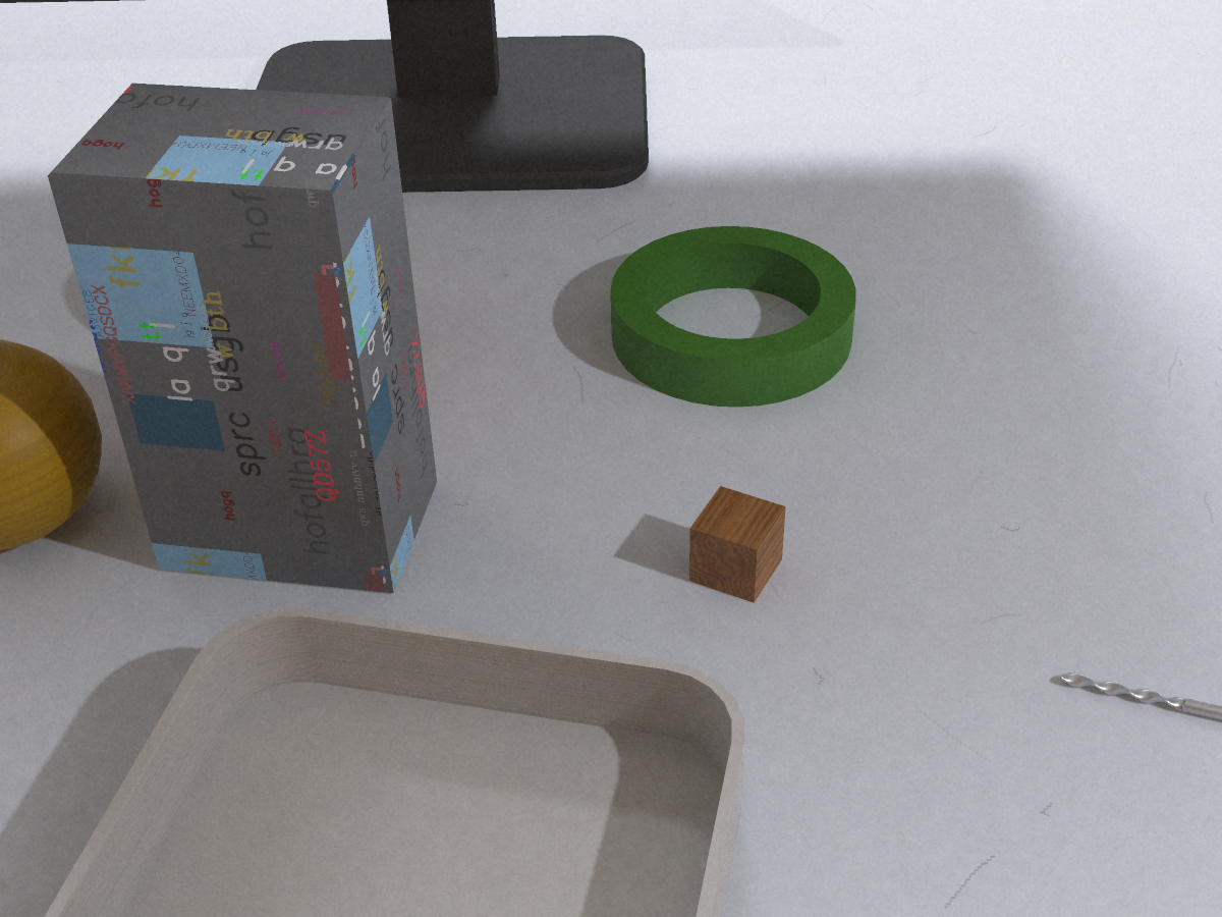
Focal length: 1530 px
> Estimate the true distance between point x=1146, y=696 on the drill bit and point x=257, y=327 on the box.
31.4 cm.
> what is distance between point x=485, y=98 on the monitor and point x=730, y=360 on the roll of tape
29.6 cm.
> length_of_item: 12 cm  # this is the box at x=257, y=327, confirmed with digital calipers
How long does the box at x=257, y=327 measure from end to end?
12 cm.
